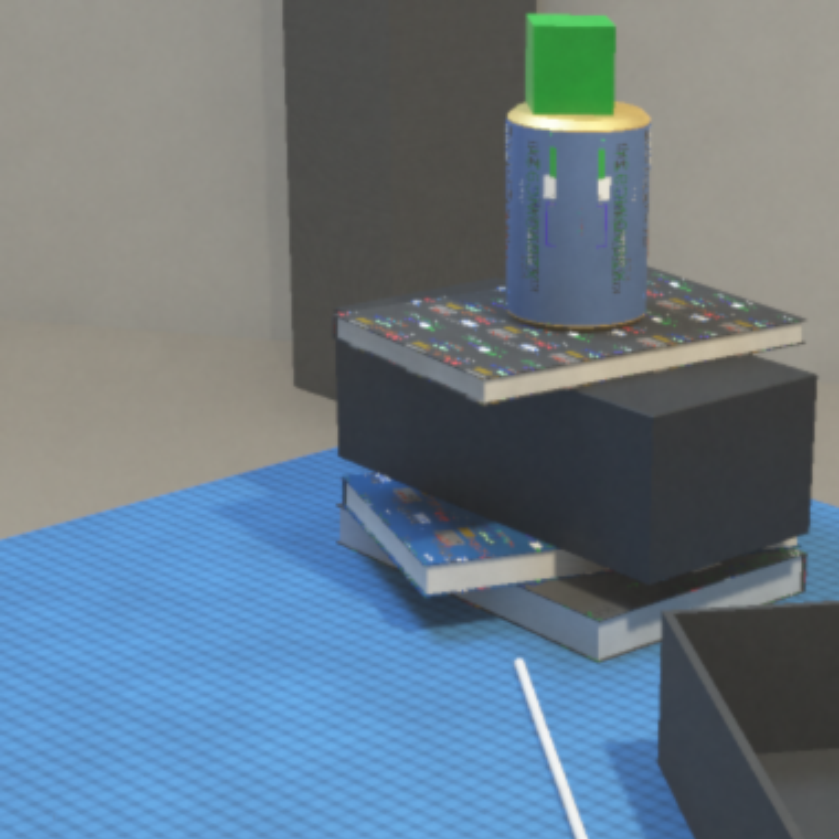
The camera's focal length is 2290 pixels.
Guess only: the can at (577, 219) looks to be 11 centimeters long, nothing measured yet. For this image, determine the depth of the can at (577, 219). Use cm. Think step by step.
Physical span: about 11.1 cm
Endpoints: (576, 332), (579, 116)
Span in the image = sqrt((579 - 576)^2 + (332 - 116)^2) = 216 px
Depth = focal length * physical span / span in the image = 2290 * 11.1 / 216 = 117.7 cm
